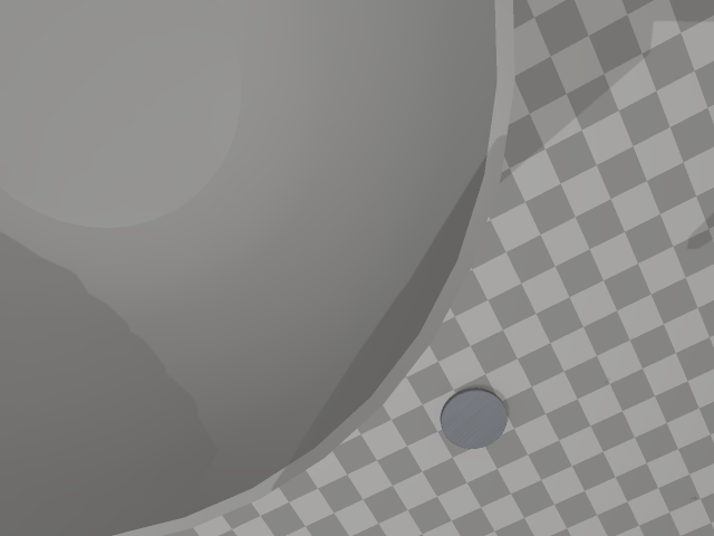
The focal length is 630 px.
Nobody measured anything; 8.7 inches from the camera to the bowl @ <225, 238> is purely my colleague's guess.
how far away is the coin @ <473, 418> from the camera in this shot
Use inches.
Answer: 7.8
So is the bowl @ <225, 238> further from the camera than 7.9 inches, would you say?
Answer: No
